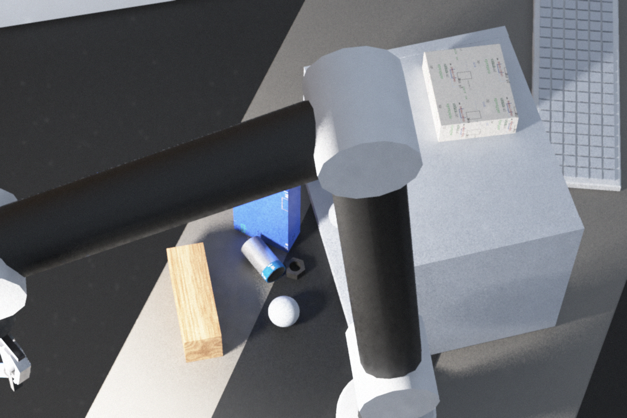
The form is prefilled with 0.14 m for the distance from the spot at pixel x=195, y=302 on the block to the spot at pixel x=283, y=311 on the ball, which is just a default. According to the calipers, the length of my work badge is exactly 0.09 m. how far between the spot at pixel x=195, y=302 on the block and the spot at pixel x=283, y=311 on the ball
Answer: ~0.12 m
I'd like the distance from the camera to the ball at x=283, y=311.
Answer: ~2.31 m
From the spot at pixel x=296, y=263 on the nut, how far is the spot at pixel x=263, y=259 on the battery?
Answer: ~0.05 m
